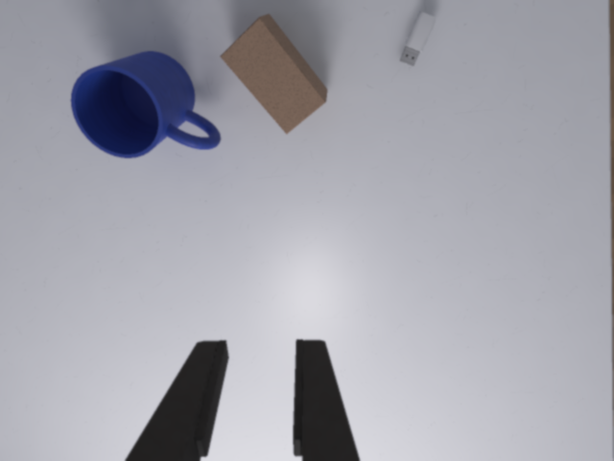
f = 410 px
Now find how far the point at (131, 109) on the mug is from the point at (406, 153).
250 mm
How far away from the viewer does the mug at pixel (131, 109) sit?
365 mm
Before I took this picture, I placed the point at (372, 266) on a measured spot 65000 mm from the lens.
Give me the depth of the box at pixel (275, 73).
300 mm
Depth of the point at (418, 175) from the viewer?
381 mm
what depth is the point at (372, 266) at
It looks closer to 437 mm, so I'd double-check that 65000 mm.
